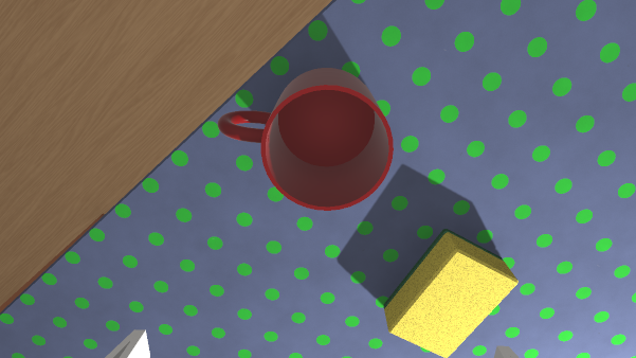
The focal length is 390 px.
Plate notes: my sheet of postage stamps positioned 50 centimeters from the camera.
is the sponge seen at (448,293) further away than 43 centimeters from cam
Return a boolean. false
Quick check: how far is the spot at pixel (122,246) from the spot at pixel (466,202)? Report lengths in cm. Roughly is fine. 33 centimeters
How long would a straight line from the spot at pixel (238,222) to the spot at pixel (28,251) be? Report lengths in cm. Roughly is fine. 111 centimeters
